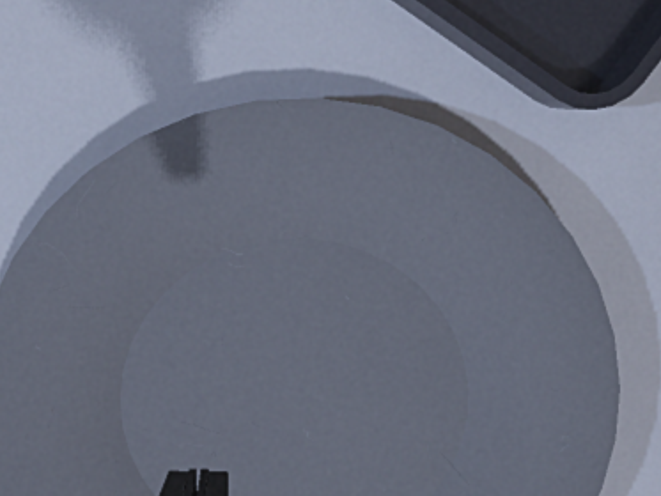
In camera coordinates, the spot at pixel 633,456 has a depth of 0.248 metres.
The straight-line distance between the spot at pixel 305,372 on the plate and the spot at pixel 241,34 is 0.122 metres.
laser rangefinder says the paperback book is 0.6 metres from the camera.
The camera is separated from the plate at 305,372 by 0.22 metres.
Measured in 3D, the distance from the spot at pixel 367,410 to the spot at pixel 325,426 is 0.017 metres.
